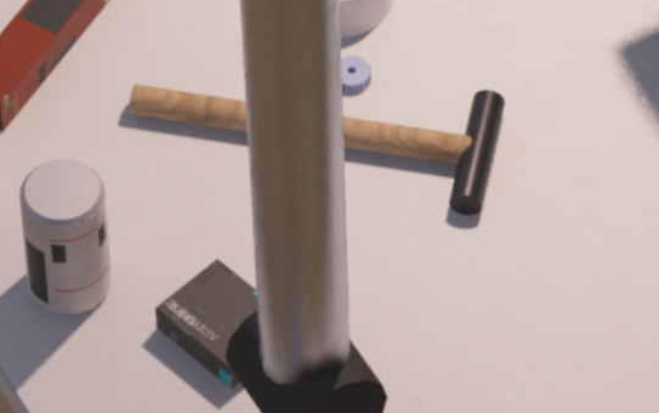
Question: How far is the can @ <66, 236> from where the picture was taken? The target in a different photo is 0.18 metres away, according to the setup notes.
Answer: 3.48 metres

